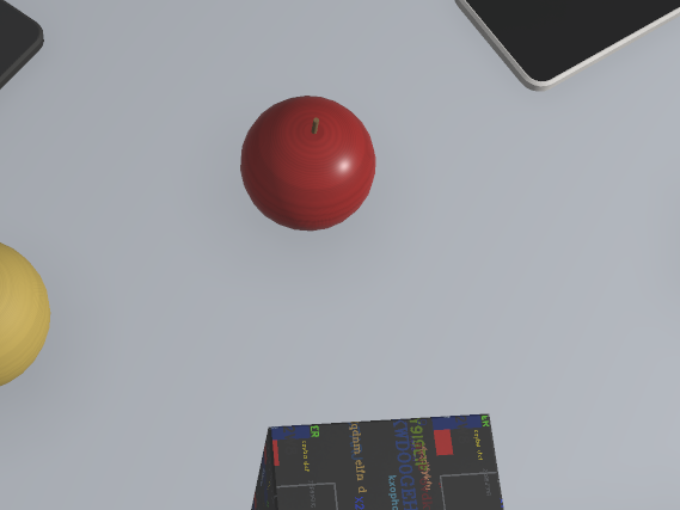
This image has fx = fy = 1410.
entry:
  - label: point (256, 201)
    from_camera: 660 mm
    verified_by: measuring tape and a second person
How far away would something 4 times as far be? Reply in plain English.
Going by the figure you gave, it's 2640 mm.
